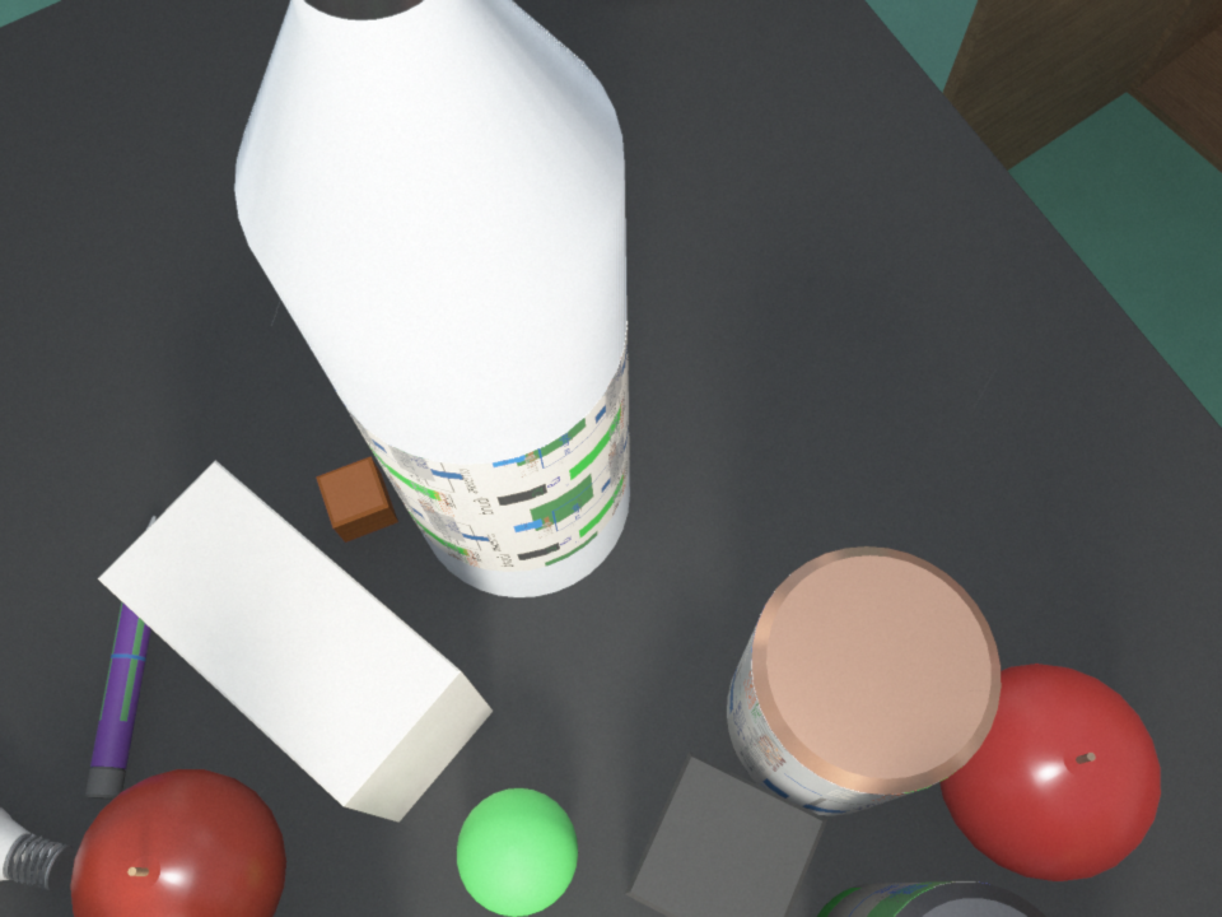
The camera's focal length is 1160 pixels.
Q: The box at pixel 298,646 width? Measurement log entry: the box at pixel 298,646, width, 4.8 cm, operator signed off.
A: 4.8 cm.
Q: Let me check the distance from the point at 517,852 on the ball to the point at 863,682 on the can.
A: 12.2 cm.
